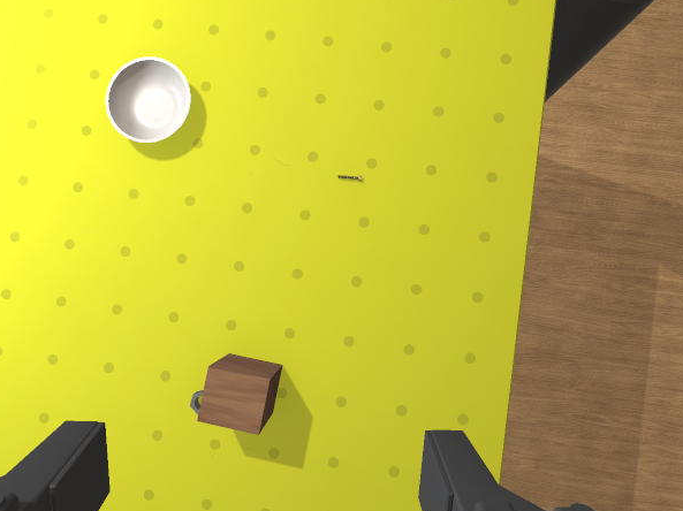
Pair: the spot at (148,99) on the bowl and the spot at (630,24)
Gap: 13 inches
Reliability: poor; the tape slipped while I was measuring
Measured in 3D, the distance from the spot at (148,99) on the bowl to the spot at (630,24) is 45 inches.
